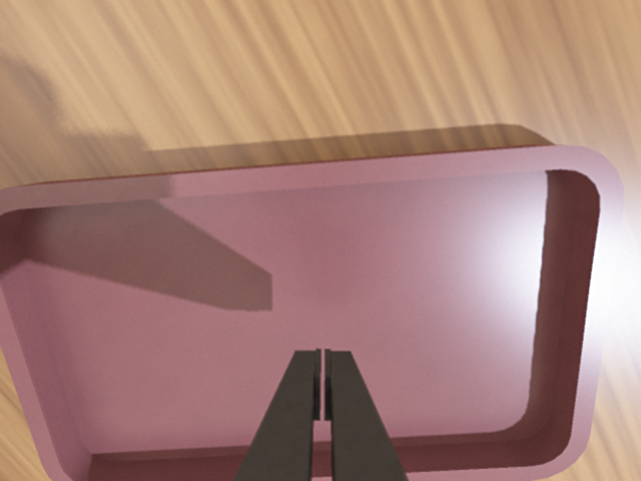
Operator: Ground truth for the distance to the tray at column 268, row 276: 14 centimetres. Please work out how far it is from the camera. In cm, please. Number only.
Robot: 14
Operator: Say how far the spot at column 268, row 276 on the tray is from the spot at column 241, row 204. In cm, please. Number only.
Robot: 2.9
